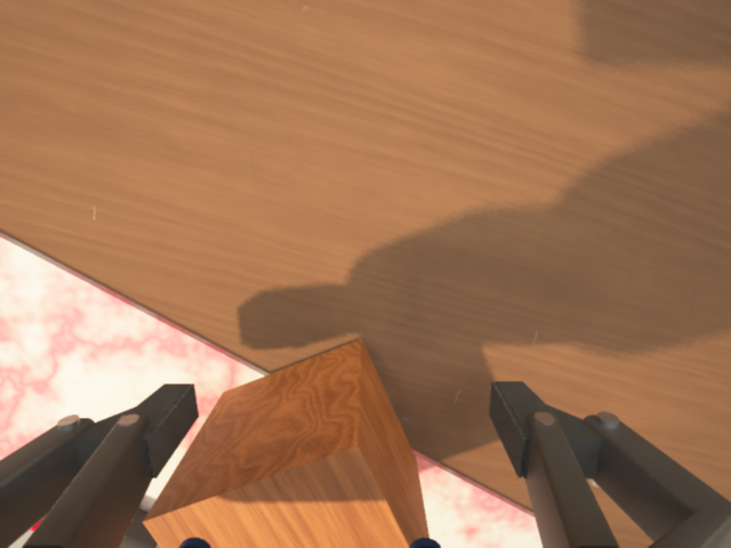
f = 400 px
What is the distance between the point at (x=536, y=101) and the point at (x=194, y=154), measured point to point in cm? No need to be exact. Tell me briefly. Around 11 cm, point to point.
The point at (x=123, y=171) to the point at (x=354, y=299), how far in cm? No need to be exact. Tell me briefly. ~9 cm
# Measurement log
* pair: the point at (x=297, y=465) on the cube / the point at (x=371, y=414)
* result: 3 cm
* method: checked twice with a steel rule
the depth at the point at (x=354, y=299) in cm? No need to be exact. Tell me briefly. Depth: 15 cm.
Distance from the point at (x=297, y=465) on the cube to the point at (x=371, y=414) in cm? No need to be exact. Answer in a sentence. I get 3 cm.
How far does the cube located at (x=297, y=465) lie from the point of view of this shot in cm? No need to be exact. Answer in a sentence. The camera is 10 cm from the cube located at (x=297, y=465).
